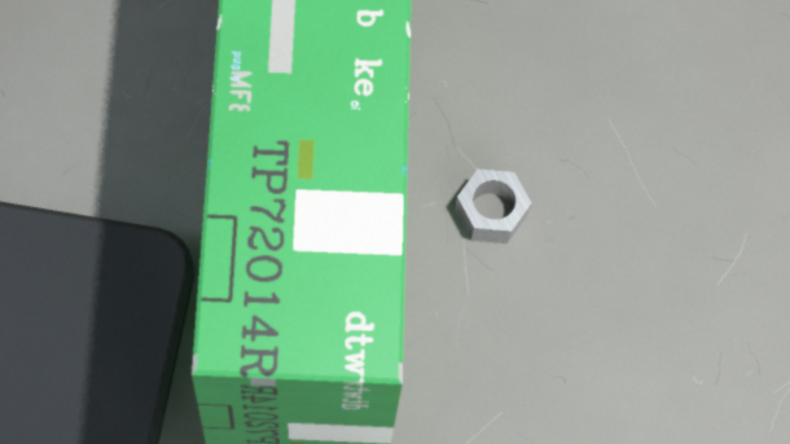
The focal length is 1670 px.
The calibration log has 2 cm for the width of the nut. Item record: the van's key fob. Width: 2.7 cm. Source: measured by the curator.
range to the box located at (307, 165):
36 cm
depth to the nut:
47 cm
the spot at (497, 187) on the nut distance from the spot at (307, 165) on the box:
12 cm
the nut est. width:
2 cm
